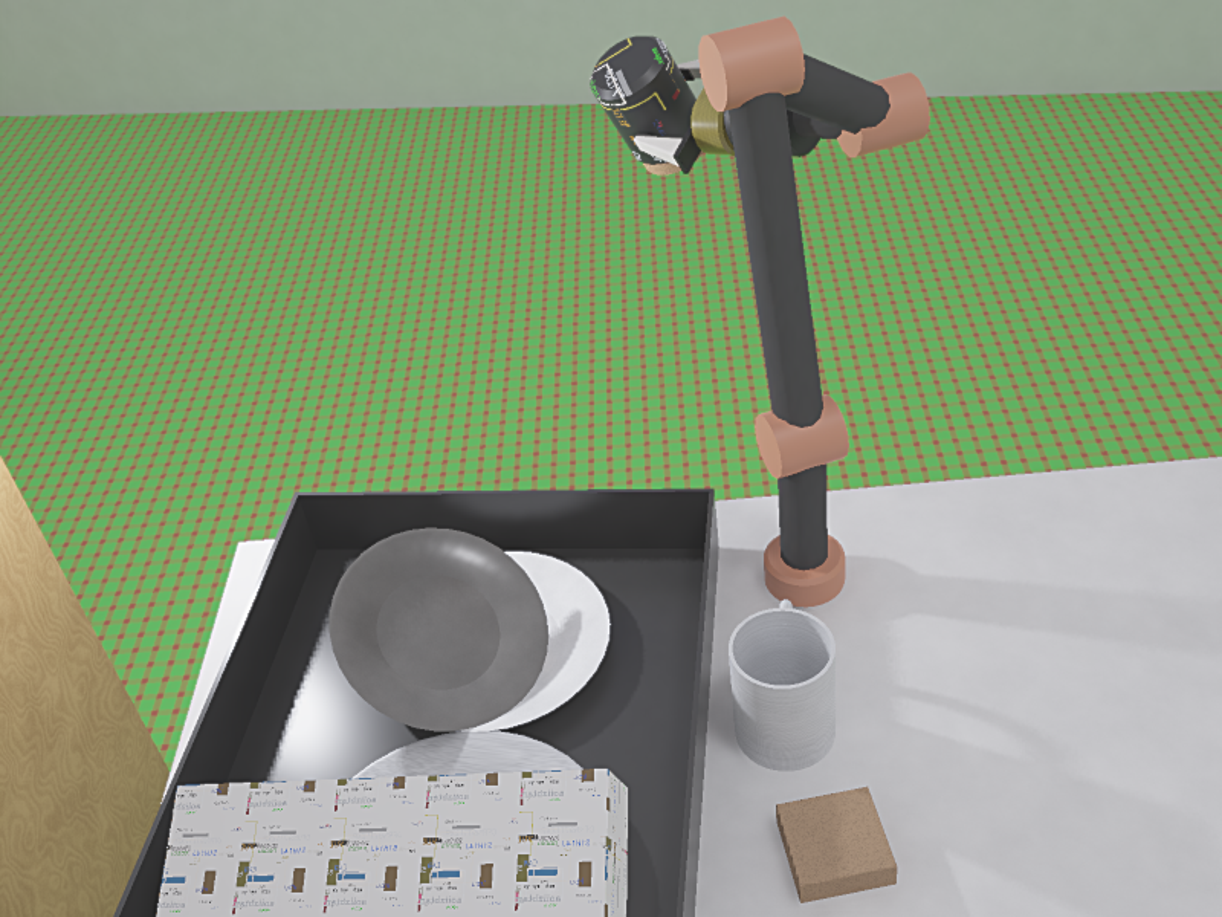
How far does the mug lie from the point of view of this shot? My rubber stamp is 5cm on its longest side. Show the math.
Real size ≈ 13.3 cm
Endpoints: (782, 601), (782, 771)
Size in pixels = 771 - 601 = 170 px
Focal length ≈ 1320 px
Depth = focal length · real size / size in pixels = 1320 · 13.3 / 170 = 103.3 cm
